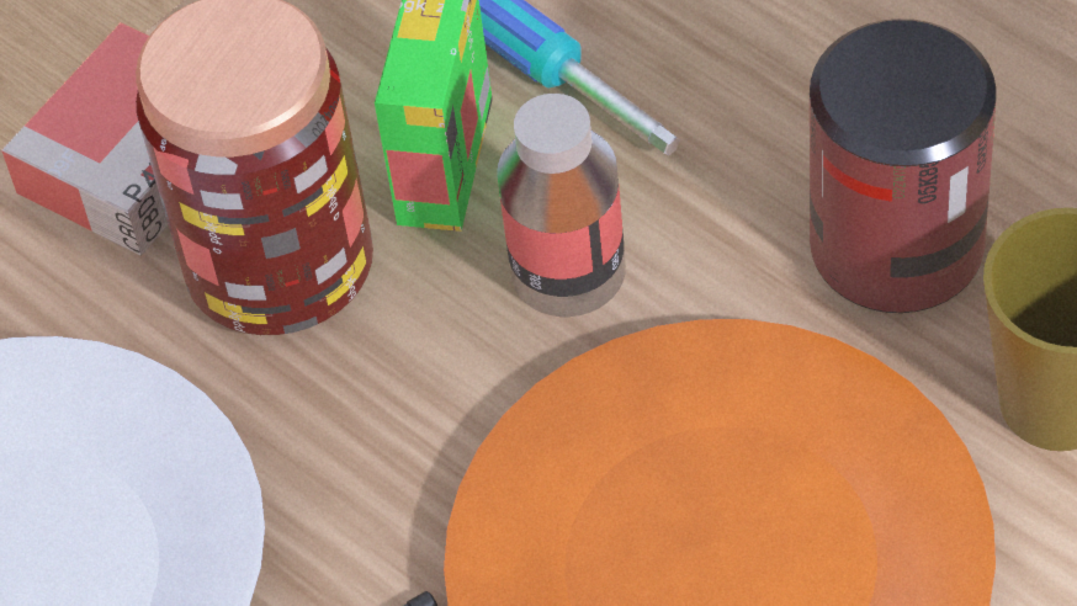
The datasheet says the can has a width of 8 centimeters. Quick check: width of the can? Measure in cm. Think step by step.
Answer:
True size = 8.0 cm (as stated)
No estimate is needed, so the answer is 8.0 cm.
